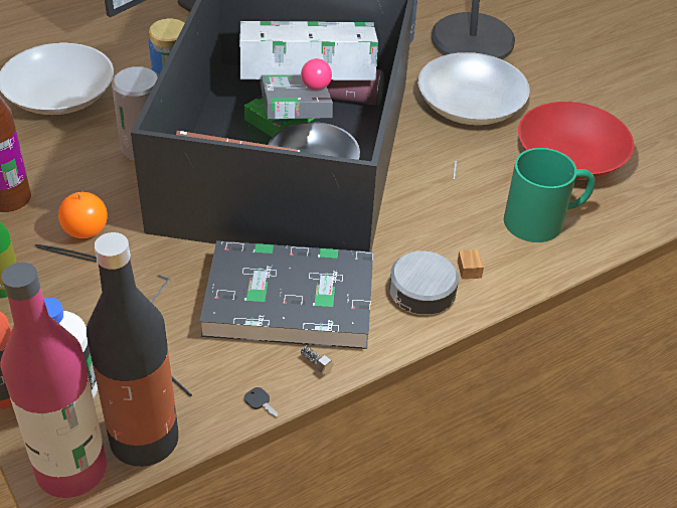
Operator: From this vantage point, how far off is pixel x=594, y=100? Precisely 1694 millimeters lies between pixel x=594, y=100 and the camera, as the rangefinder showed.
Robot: The range from the camera to pixel x=594, y=100 is 1694 millimeters.
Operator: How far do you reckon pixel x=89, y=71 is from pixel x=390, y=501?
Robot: Pixel x=89, y=71 and pixel x=390, y=501 are 1156 millimeters apart.
